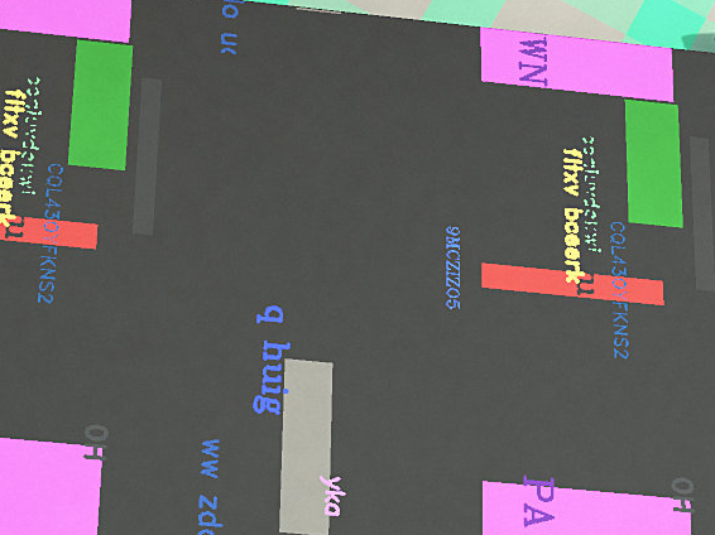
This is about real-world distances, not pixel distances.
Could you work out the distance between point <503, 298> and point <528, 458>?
41 mm
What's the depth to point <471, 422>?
Approximately 635 mm.
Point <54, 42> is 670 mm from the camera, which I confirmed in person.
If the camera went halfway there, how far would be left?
That would be 335 mm.
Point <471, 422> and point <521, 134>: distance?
It comes to 80 mm.
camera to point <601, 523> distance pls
It's 643 mm away.
